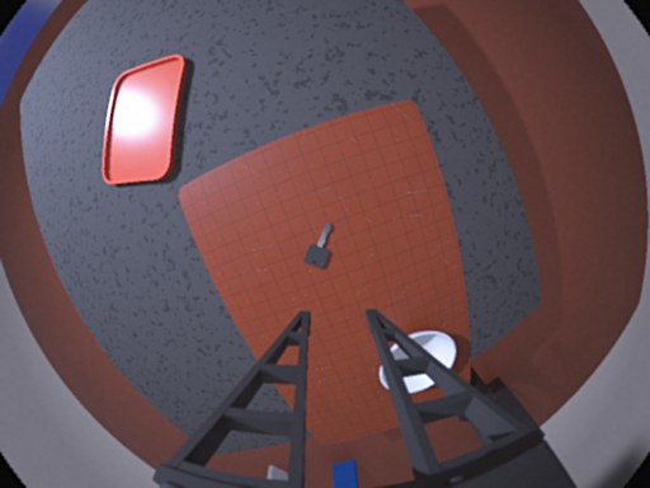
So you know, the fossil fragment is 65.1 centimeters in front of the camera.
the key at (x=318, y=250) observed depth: 28.1 centimeters.
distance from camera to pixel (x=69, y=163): 24.1 centimeters.
